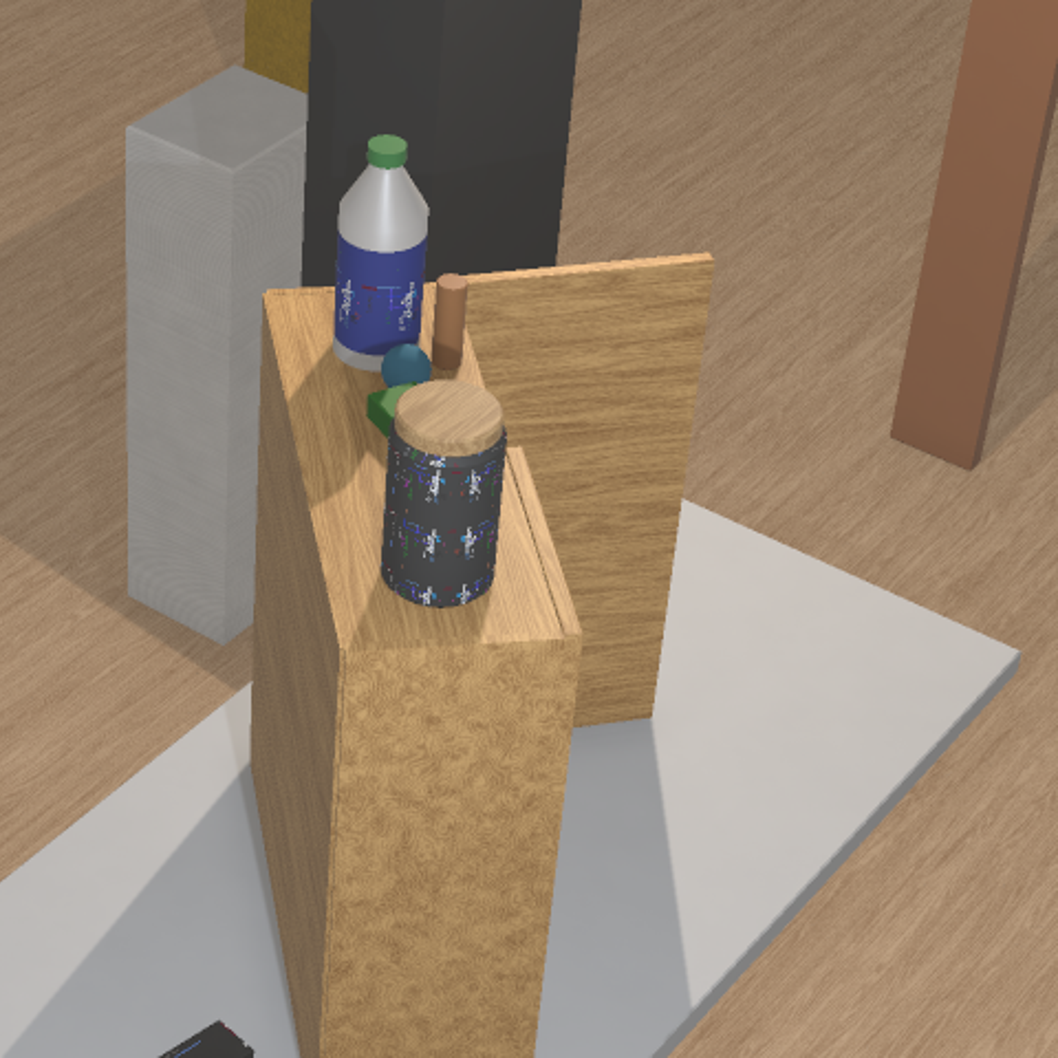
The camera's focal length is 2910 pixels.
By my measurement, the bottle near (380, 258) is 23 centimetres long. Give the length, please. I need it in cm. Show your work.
Actual size = 23.0 cm (given)
There's nothing to calculate: the length is 23.0 cm.
